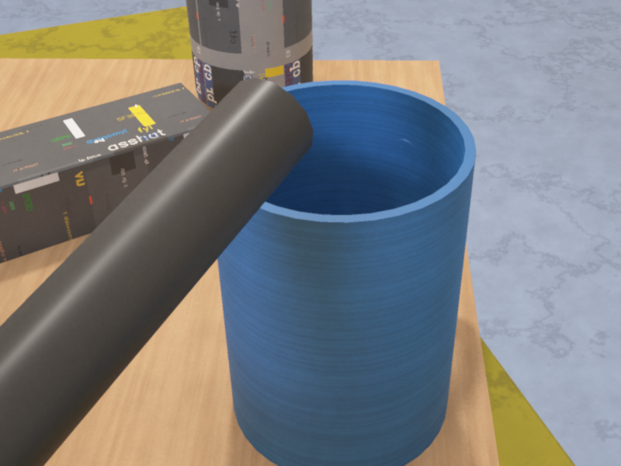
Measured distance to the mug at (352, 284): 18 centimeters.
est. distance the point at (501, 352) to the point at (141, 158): 86 centimeters
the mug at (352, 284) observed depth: 18 centimeters
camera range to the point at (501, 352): 109 centimeters
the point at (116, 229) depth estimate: 13 centimeters
